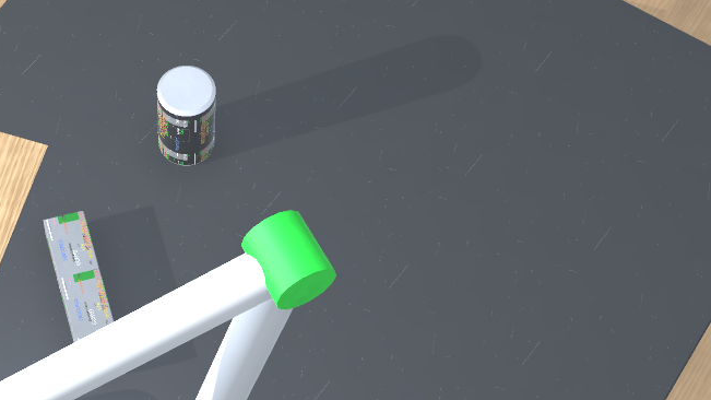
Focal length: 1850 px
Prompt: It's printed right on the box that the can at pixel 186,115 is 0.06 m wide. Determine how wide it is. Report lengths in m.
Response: 0.06 m

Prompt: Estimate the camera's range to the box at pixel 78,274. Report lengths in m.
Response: Approximately 1.94 m

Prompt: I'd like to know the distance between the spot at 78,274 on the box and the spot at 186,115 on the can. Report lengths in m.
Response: Approximately 0.2 m

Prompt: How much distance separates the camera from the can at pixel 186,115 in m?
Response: Approximately 1.94 m

